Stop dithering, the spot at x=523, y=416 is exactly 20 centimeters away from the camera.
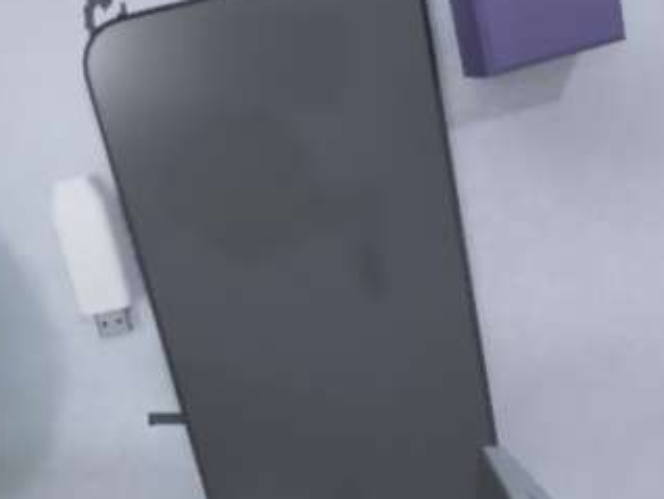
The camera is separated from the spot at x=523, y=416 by 20 centimeters.
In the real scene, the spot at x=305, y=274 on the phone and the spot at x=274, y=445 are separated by 4.6 centimeters, point to point.
